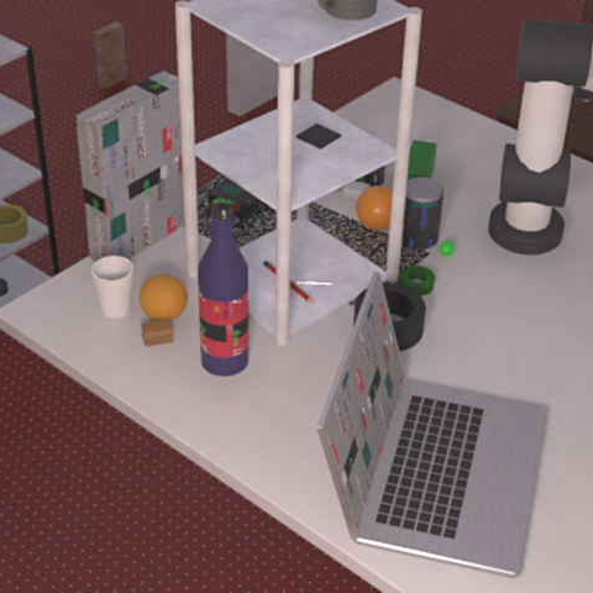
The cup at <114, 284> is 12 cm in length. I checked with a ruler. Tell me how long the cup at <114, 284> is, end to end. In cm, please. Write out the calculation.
Physical span ≈ 12.0 cm (your figure)
So the length is 12.0 cm.
